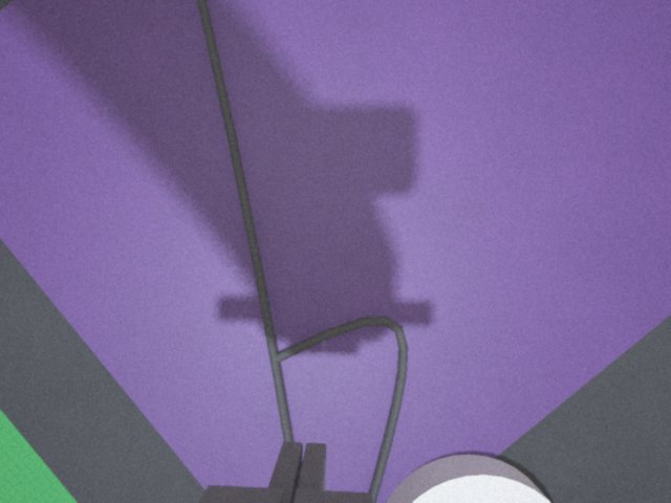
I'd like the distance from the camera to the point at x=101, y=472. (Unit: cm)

about 25.5cm

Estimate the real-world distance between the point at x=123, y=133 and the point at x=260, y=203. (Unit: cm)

about 8.9cm

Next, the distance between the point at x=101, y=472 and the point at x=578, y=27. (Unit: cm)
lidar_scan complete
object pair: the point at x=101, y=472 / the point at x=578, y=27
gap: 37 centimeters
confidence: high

37cm

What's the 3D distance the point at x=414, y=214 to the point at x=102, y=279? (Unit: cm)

about 18cm

